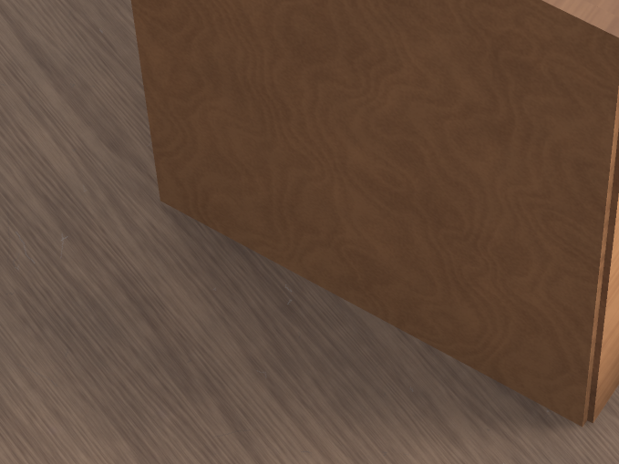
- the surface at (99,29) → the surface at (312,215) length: 0.22 metres
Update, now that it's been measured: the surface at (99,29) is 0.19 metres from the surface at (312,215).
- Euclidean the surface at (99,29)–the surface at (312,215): 0.19 metres
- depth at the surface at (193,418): 1.22 metres
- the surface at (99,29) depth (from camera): 1.34 metres
